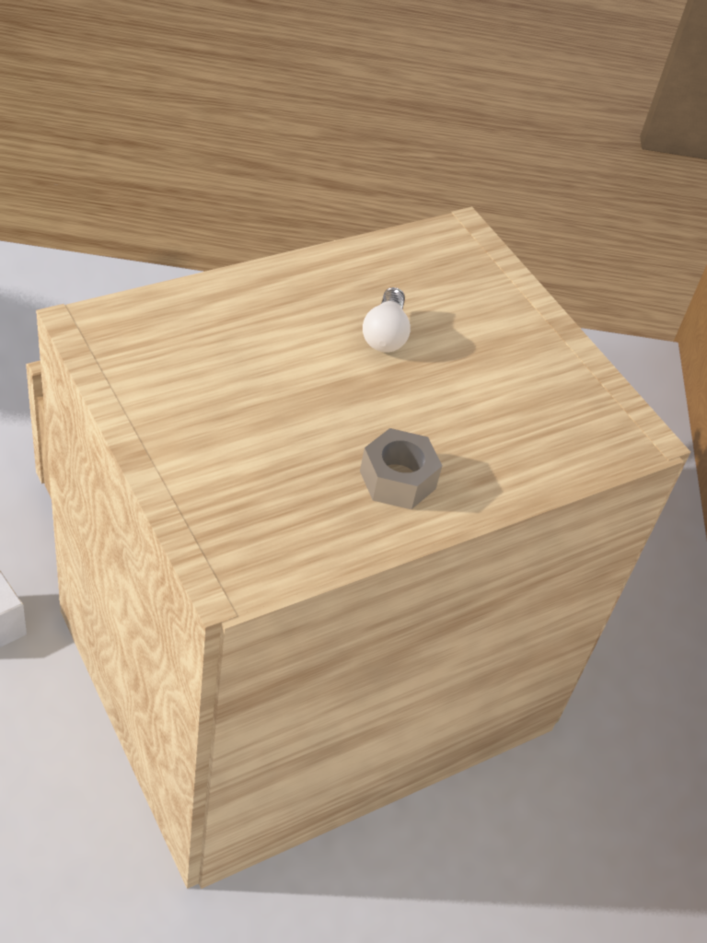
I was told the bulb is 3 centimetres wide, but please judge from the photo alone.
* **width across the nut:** 4 centimetres
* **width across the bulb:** 2 centimetres
